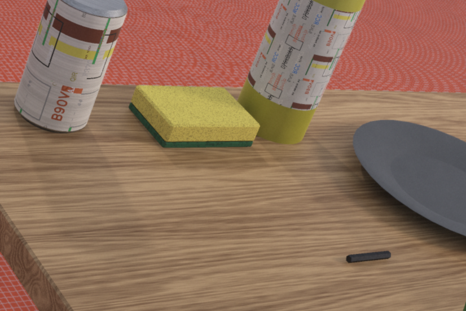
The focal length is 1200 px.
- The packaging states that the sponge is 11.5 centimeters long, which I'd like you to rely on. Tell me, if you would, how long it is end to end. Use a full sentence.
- The overall length of the sponge works out to 11.5 centimeters.
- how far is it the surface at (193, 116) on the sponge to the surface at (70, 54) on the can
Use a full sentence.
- Going straight from the surface at (193, 116) on the sponge to the surface at (70, 54) on the can covers 15.2 centimeters.
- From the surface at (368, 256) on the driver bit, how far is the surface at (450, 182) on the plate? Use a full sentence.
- The distance from the surface at (368, 256) on the driver bit to the surface at (450, 182) on the plate is 23.2 centimeters.
